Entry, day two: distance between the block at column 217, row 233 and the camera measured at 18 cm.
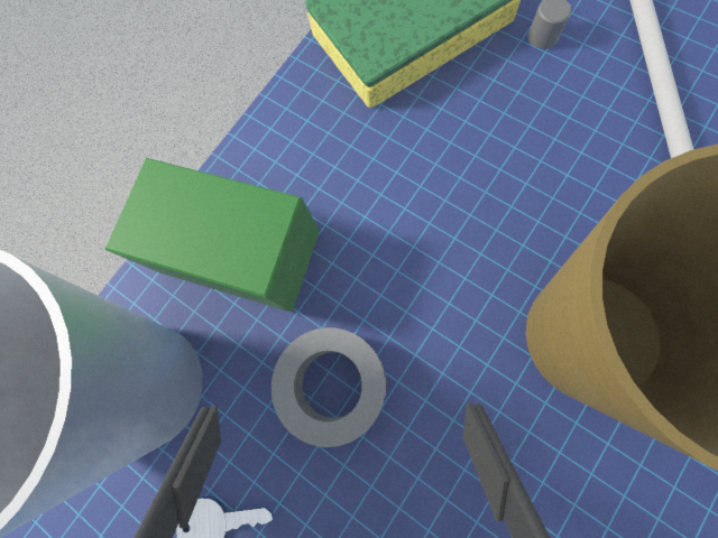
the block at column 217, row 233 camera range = 18 cm
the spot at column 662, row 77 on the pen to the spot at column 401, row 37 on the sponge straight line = 13.9 cm
